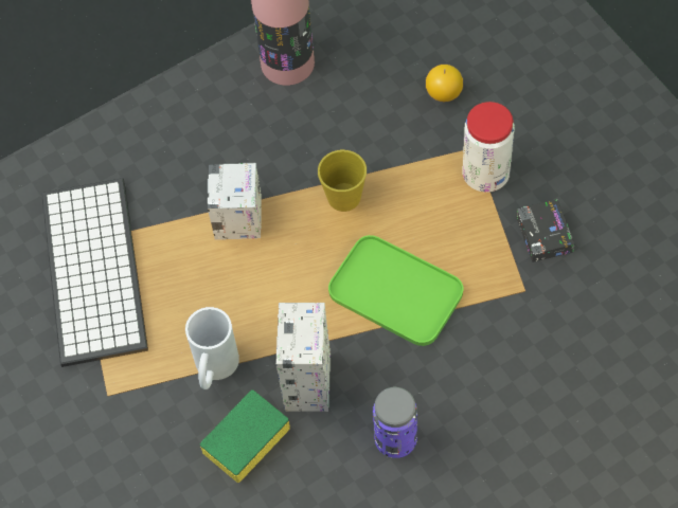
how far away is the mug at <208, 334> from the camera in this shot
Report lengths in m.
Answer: around 2.26 m
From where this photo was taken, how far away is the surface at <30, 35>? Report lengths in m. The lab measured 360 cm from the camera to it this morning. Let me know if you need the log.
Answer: 3.6 m
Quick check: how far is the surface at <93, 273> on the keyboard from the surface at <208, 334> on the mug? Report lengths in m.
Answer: around 0.21 m
